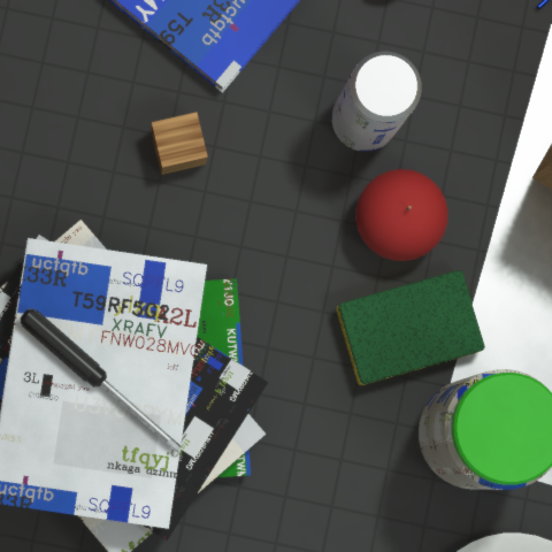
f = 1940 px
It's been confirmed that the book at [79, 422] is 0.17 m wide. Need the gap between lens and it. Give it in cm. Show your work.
Actual size = 17.0 cm (your figure)
Opposite edges: (7, 370), (187, 396)
Size in pixels = √((187 − 7)² + (396 − 370)²) = 182 px
Distance = focal length × actual size / size in pixels = 1940 × 17.0 / 182 = 181.2 cm
